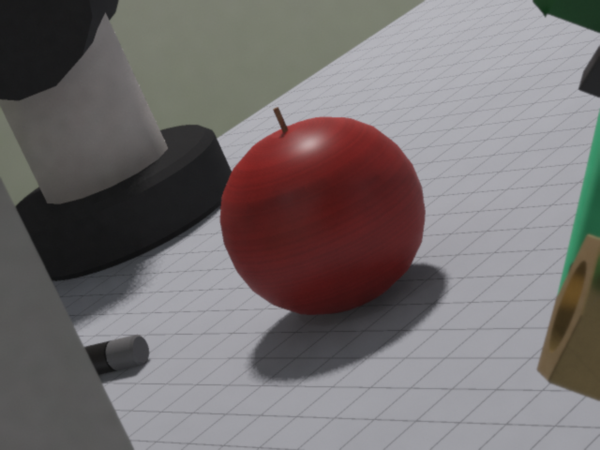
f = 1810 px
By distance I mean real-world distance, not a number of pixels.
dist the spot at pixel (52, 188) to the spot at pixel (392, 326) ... 319 millimeters
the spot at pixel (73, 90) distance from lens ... 945 millimeters
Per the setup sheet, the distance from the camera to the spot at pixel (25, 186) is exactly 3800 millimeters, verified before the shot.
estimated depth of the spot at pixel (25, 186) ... 3800 millimeters
